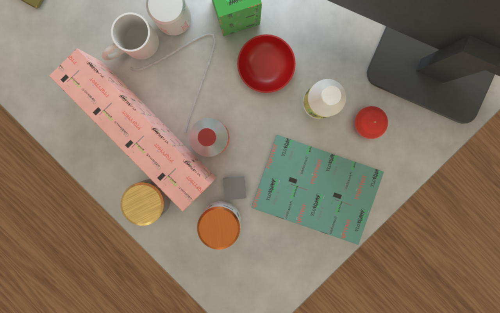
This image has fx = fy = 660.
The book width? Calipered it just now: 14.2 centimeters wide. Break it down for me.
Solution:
True size = 14.2 cm (your figure)
Answer: 14.2 cm
